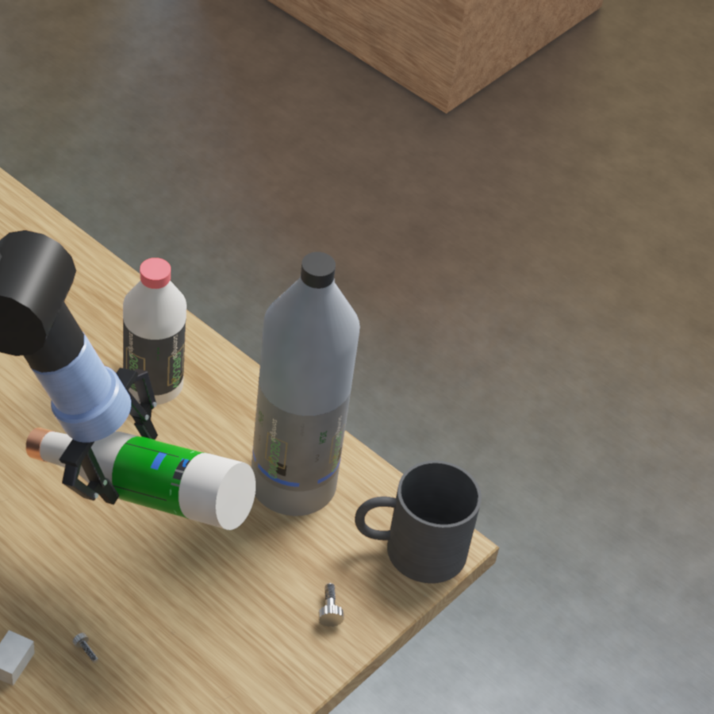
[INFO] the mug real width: 0.4 feet
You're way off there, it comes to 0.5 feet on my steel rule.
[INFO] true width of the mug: 0.5 feet
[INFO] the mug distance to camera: 7.8 feet
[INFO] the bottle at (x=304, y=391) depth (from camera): 7.2 feet
